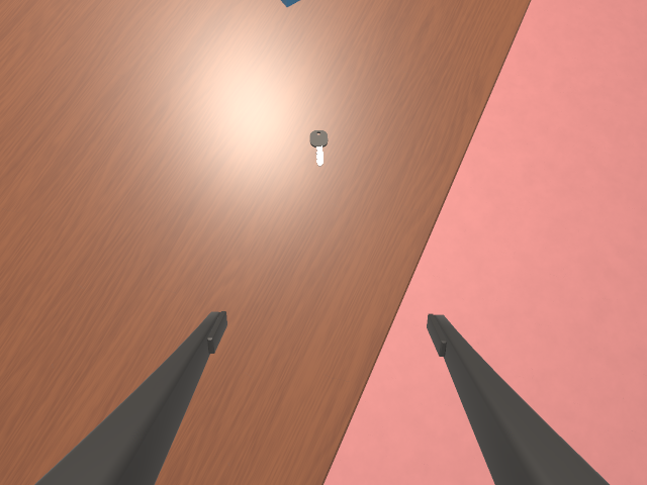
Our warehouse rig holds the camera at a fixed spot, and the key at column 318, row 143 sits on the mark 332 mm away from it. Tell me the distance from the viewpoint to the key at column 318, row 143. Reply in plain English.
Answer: Along the camera's viewing axis, the key at column 318, row 143 is 332 mm out.
